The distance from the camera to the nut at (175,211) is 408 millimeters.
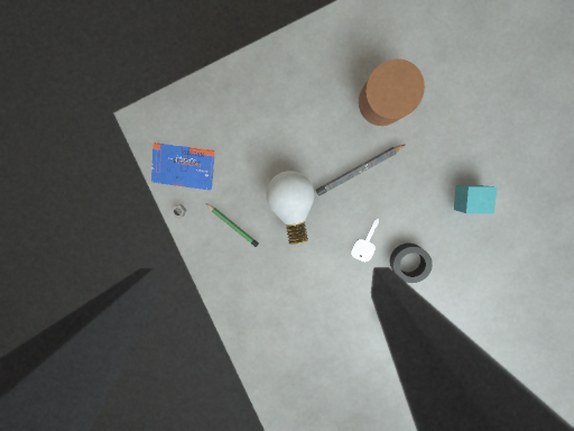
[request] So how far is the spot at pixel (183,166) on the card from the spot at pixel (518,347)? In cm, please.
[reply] ~51.7 cm.
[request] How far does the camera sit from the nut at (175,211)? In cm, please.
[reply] 40.8 cm.
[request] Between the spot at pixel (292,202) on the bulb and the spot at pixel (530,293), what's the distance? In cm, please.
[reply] ~34 cm.
